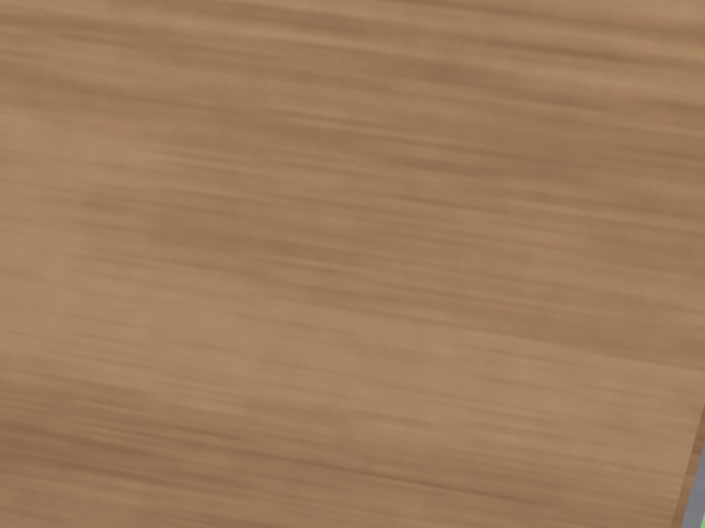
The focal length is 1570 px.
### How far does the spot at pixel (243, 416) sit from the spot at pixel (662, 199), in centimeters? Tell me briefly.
It comes to 9.7 centimetres.

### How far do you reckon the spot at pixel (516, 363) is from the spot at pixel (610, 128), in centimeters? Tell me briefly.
The distance is about 5.4 centimetres.

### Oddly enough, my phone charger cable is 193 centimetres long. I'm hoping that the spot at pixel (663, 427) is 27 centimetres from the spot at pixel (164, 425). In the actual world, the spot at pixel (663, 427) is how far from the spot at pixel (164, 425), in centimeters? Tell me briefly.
9.8 centimetres

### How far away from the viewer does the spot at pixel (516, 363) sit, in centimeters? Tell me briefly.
29.4 centimetres or so.

